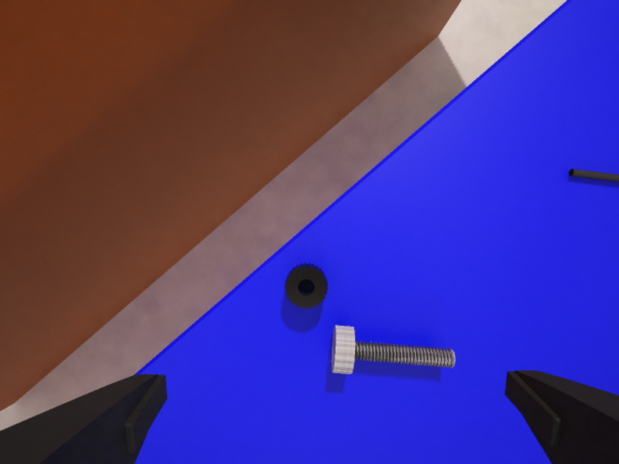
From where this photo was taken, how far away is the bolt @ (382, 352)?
18.5 cm
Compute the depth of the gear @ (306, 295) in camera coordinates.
18.3 cm
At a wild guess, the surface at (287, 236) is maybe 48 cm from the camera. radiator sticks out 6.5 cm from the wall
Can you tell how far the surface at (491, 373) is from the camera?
20 cm
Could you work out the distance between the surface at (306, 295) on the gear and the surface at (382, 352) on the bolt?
5 cm
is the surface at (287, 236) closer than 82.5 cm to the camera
no
